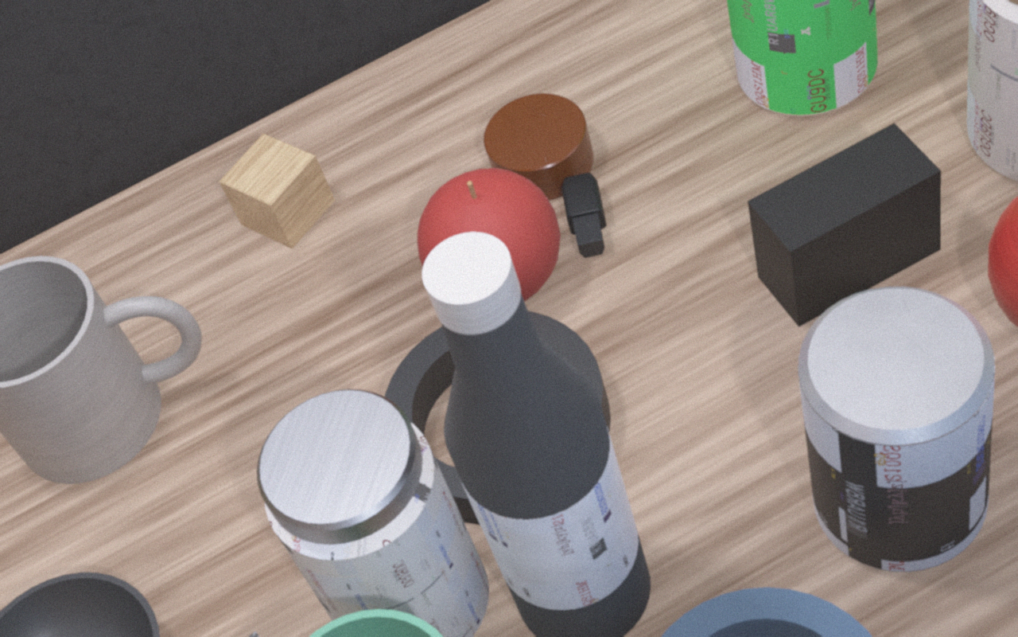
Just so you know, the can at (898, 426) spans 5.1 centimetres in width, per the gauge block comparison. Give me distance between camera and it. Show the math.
Physical size = 5.1 cm (as stated)
Edge pixels: (805, 429), (991, 429)
Size in pixels = 991 − 805 = 186 px
Focal length ≈ 1660 px
Depth = focal length × physical size / size in pixels = 1660 × 5.1 / 186 = 45.5 cm
